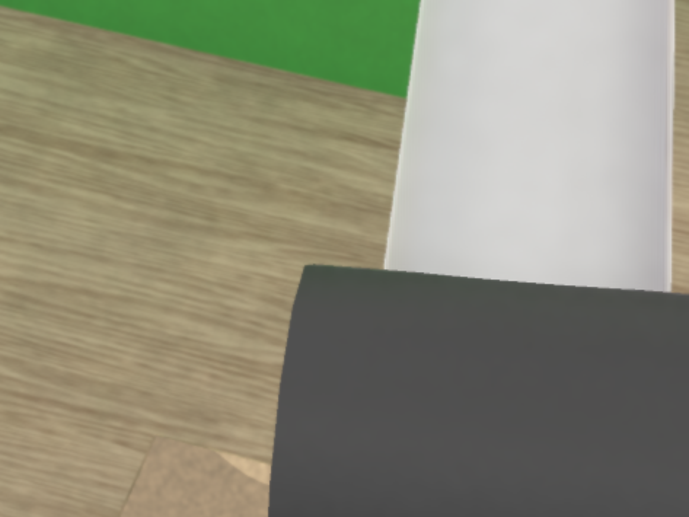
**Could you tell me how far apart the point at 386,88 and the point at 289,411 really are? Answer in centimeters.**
Around 159.4 centimeters.

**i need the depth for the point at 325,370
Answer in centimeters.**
Around 45.6 centimeters.

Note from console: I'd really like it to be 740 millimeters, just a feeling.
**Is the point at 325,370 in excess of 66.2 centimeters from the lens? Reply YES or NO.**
NO.

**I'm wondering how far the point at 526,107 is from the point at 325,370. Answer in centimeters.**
Around 10.2 centimeters.

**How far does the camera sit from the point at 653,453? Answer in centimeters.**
Around 44.6 centimeters.

